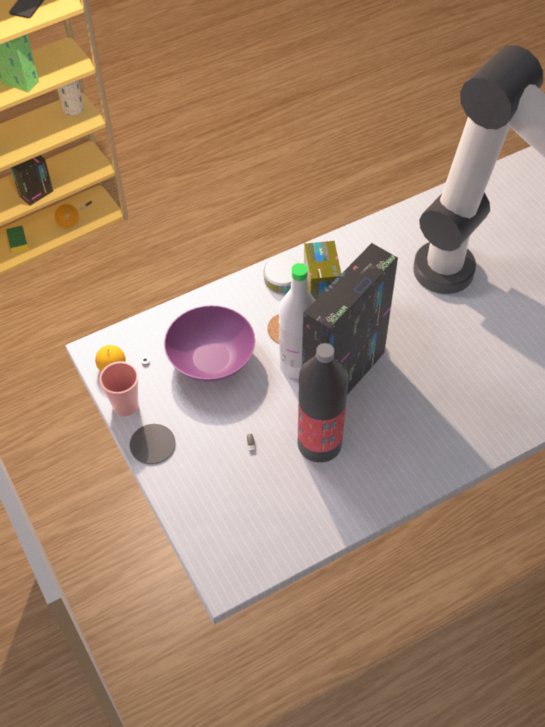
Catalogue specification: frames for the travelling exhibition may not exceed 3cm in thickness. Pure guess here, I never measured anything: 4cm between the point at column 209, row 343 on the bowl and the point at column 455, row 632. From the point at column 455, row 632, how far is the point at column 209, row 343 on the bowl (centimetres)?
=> 111
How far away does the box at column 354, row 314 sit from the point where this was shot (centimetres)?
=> 178
